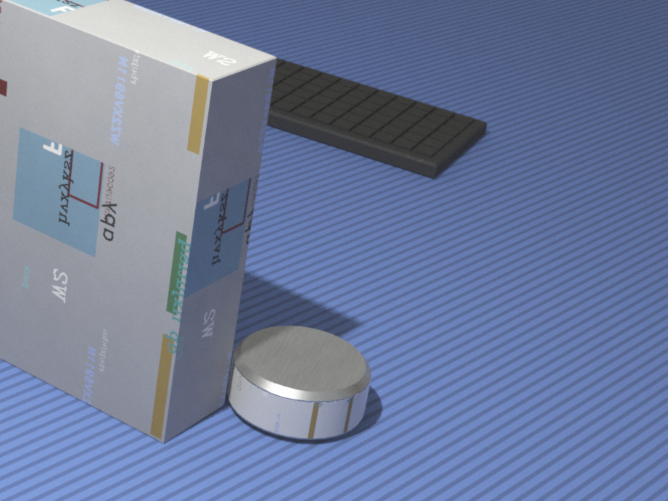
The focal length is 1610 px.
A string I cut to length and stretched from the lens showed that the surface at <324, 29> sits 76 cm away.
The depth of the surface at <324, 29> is 76 cm.
